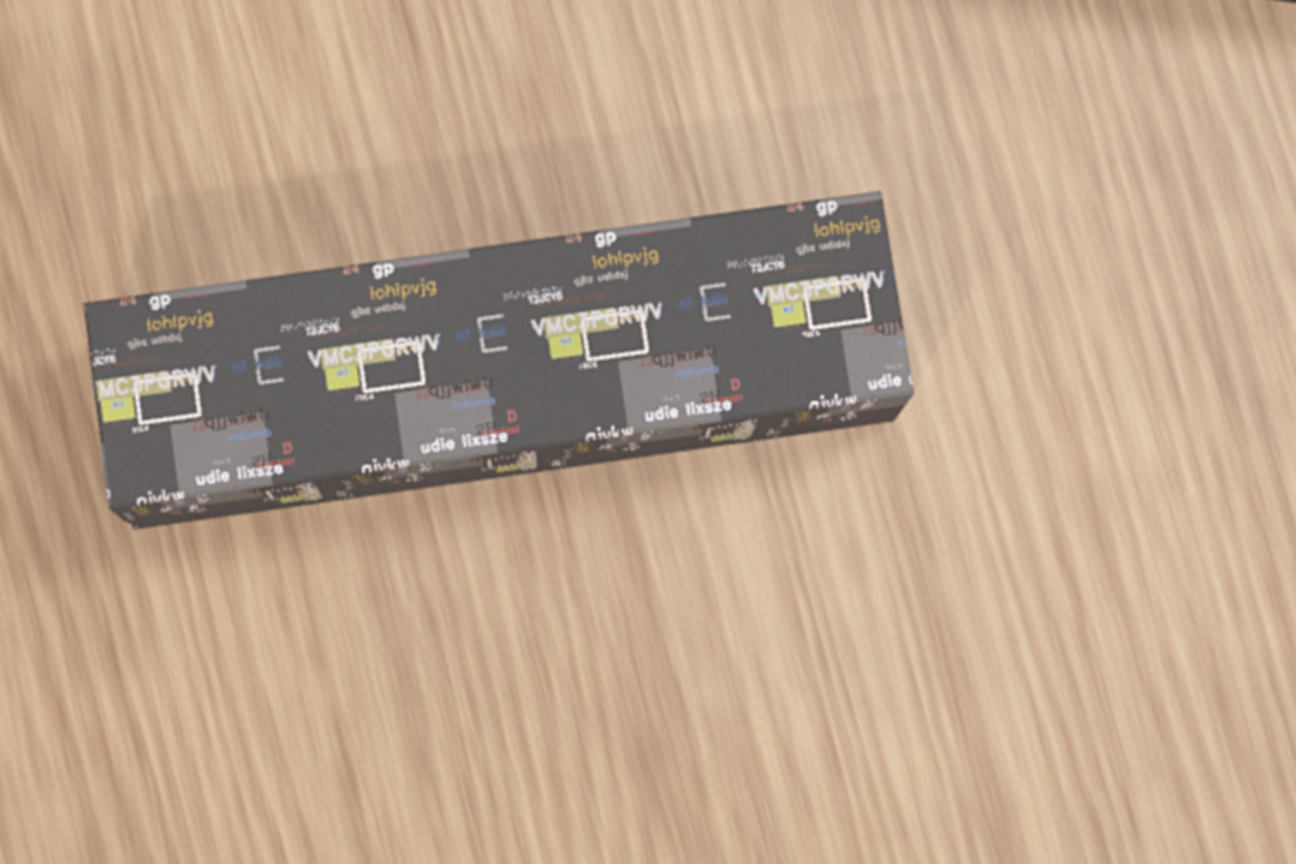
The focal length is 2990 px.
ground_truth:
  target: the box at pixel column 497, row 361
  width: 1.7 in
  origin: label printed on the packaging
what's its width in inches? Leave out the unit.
1.7

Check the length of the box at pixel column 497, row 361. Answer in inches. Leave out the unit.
5.6

